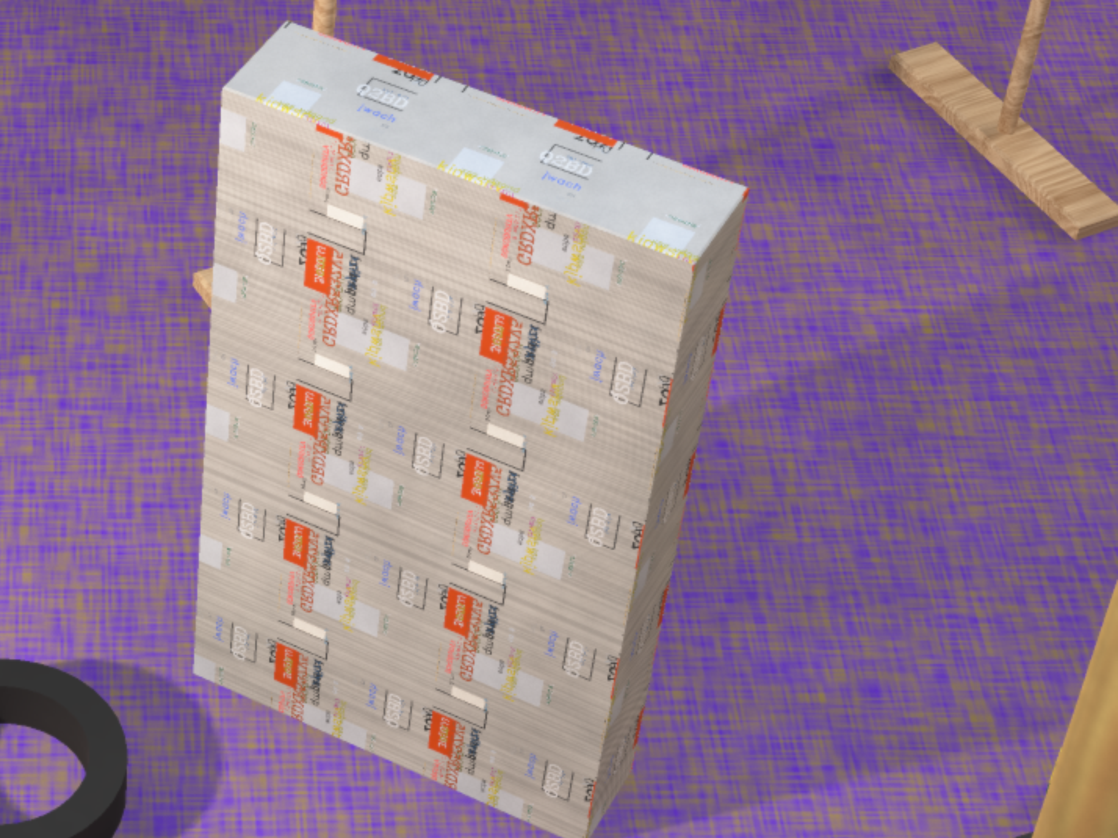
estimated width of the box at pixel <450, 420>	19.5 cm
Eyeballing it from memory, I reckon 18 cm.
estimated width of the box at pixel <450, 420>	19.5 cm
